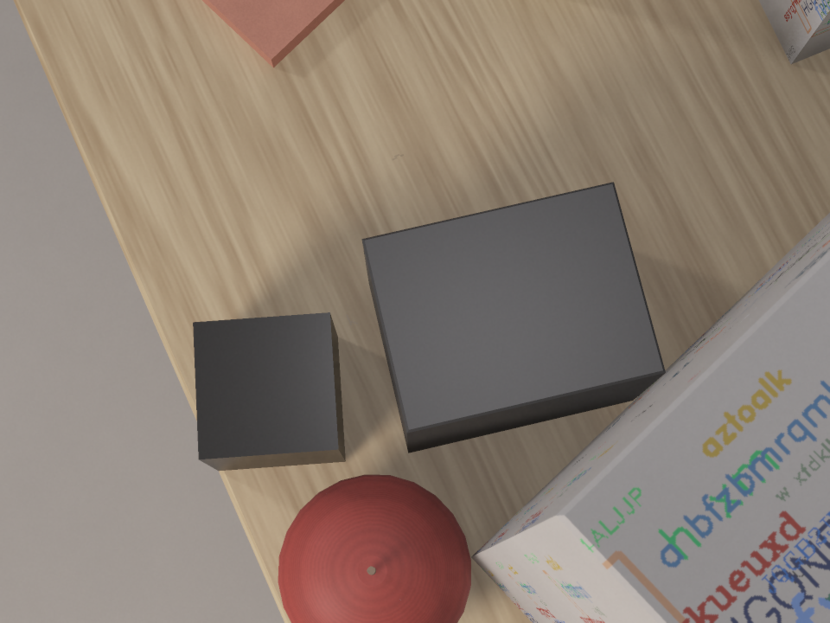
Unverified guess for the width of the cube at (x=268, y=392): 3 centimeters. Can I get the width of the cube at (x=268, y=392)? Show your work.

Depth ≈ 45.0 cm
Edges: (197, 396), (340, 387)
Apparent size = √((340 − 197)² + (396 − 387)²) = 143 px
Focal length ≈ 1370 px
Physical size = depth × apparent size / focal length = 45.0 × 143 / 1370 = 4.7 cm
